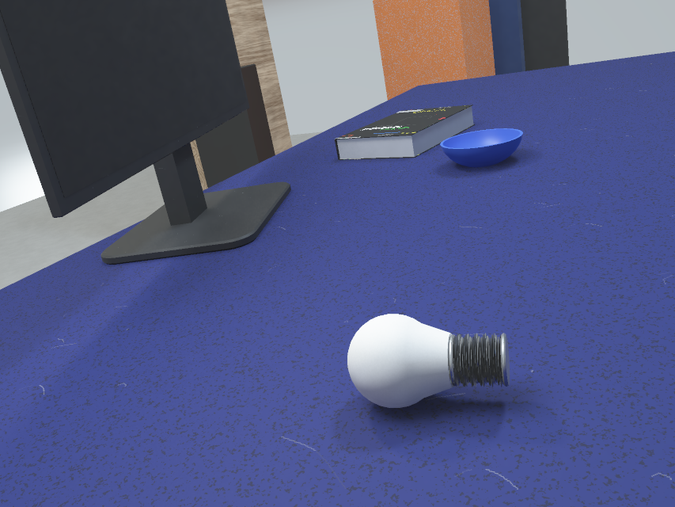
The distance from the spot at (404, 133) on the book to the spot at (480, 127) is 167 mm.
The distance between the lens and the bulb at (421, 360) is 291 mm.
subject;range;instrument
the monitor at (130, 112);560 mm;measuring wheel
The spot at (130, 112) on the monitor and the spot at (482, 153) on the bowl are 375 mm apart.
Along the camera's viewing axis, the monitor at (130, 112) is 560 mm out.
